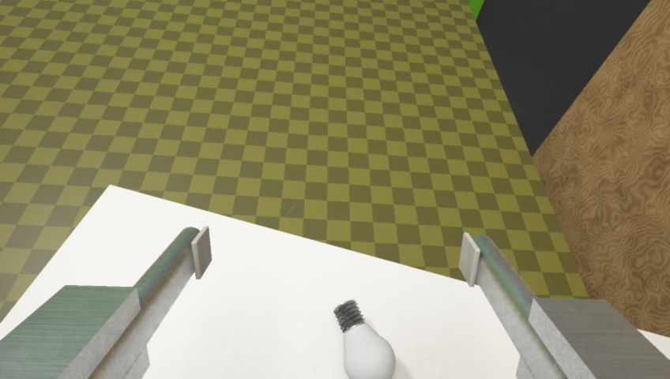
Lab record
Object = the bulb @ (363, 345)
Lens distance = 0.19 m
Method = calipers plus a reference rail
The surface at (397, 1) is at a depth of 0.455 m.
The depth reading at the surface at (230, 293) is 0.224 m.
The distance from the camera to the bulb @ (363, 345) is 0.19 m.
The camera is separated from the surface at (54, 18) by 0.365 m.
